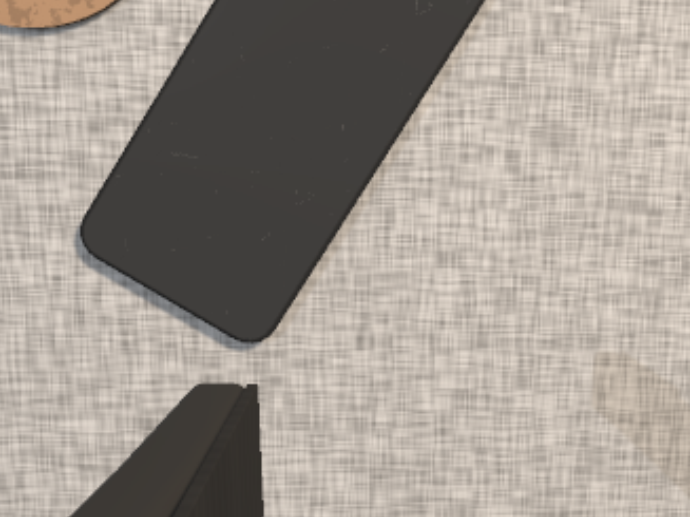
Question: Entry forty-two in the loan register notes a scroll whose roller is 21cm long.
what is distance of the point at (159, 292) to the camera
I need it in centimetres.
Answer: roughly 30.2cm

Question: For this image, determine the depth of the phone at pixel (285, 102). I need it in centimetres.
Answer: roughly 28.6cm

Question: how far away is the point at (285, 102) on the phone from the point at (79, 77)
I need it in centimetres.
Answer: roughly 7.1cm

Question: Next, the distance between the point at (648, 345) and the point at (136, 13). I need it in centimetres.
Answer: roughly 21.4cm

